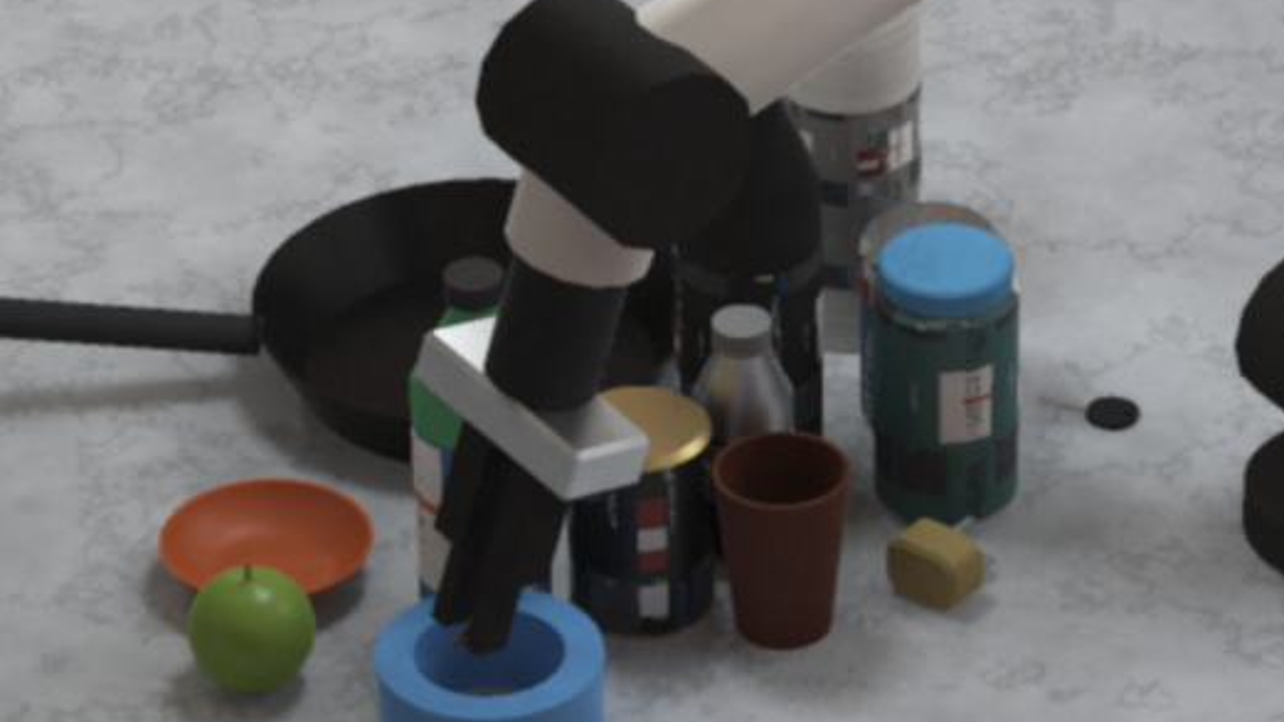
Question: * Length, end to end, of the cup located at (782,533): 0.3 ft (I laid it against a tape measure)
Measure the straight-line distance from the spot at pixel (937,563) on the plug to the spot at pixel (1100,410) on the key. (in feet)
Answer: 0.6 ft.

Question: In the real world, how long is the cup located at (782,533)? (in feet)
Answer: 0.3 ft.

